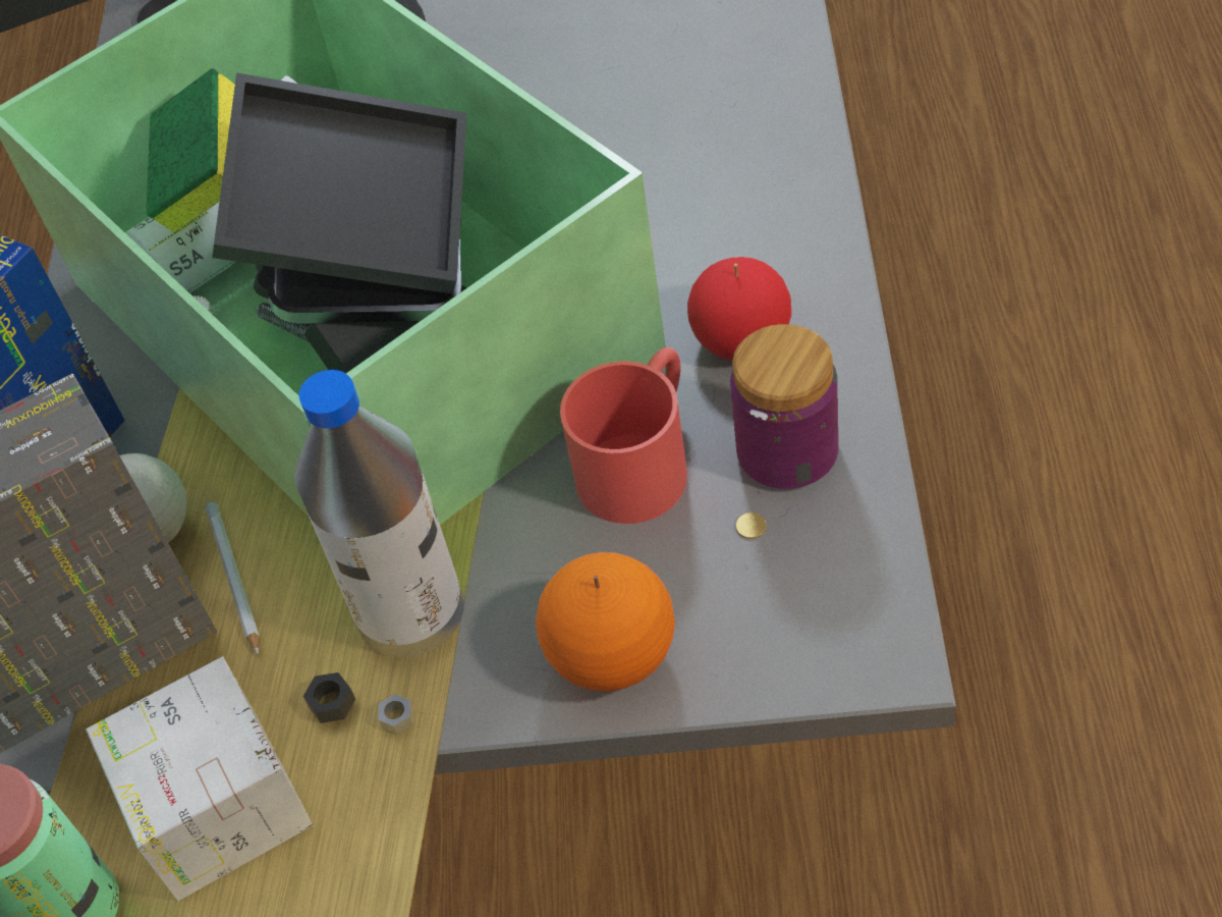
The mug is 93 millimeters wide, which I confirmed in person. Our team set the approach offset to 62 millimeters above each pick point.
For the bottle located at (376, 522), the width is 86 millimeters.
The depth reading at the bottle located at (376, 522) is 1236 millimeters.
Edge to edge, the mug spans 93 millimeters.
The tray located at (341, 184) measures 190 millimeters across.
